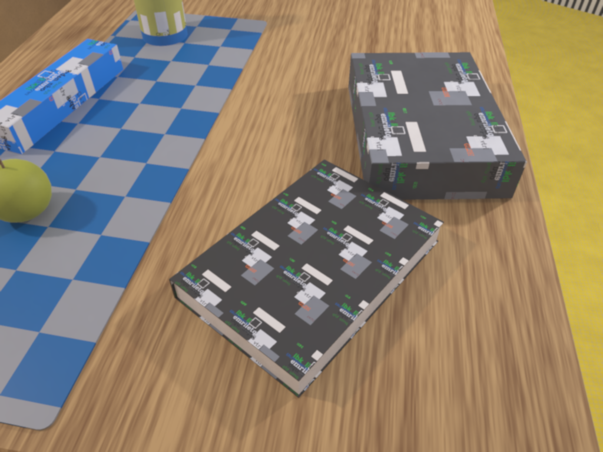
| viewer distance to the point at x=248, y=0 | 85 cm |
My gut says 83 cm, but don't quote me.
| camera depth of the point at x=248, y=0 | 85 cm |
